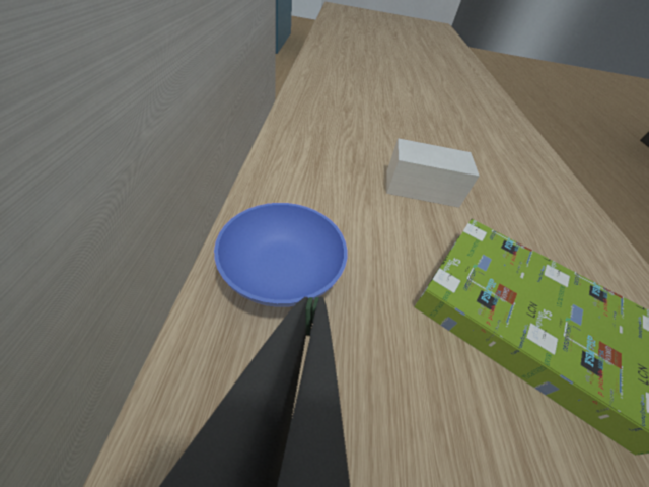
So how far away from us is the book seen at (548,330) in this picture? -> The camera is 233 mm from the book seen at (548,330).
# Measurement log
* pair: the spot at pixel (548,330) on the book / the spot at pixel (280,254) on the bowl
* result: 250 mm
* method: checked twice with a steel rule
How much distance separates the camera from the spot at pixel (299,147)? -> The camera is 451 mm from the spot at pixel (299,147).
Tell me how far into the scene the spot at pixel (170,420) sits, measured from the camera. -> That's 201 mm.
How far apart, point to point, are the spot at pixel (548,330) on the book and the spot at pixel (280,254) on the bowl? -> The answer is 250 mm.
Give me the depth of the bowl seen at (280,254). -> That's 303 mm.
